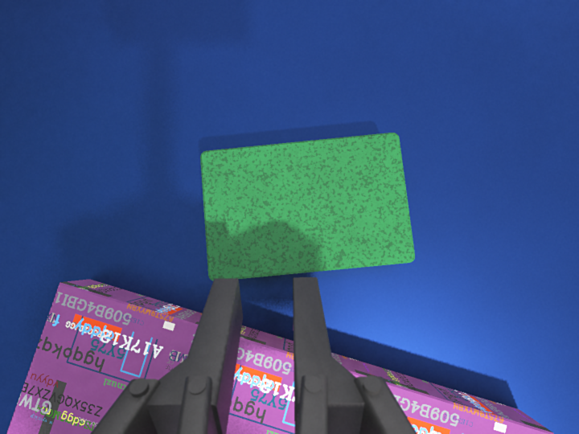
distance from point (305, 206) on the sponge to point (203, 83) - 9.9 cm
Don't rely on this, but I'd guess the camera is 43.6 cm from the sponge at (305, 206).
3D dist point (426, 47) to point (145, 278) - 20.8 cm
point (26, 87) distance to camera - 21.2 cm
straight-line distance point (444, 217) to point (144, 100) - 18.4 cm
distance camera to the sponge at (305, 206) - 17.6 cm
